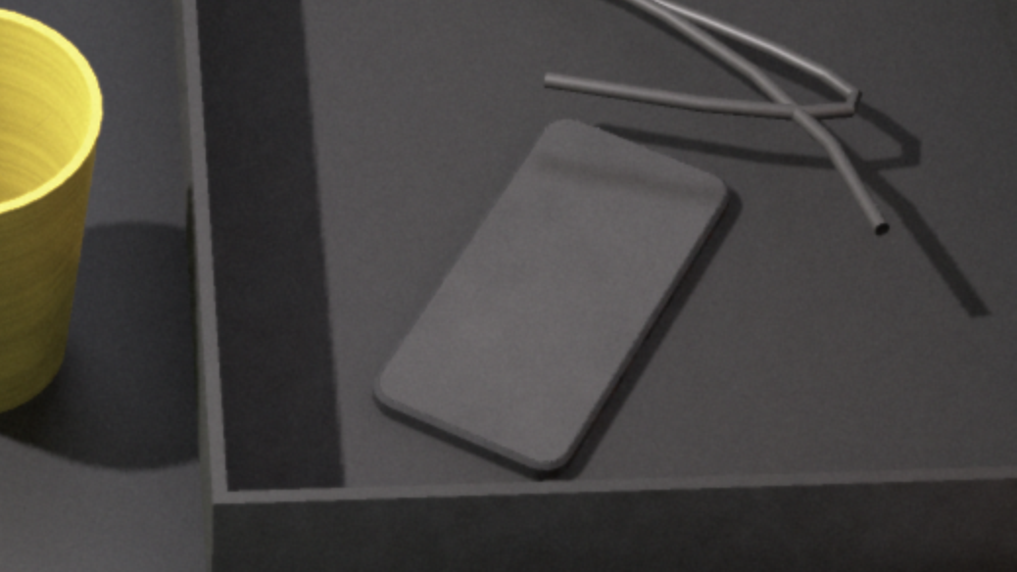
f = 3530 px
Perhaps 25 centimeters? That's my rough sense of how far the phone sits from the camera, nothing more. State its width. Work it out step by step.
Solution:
Depth ≈ 117.5 cm
Opposite edges: (467, 243), (640, 350)
Size in the image = sqrt((640 - 467)^2 + (350 - 243)^2) = 203 px
Real size = depth * size in the image / focal length = 117.5 * 203 / 3530 = 6.8 cm
